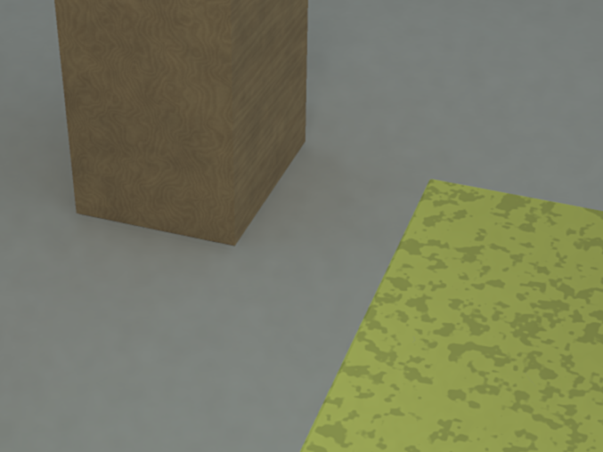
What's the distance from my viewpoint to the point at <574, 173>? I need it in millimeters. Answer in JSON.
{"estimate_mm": 2509}

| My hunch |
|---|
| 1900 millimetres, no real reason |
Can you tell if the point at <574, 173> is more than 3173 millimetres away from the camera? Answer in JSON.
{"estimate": false}

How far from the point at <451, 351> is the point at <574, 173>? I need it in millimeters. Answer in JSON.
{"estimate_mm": 1873}

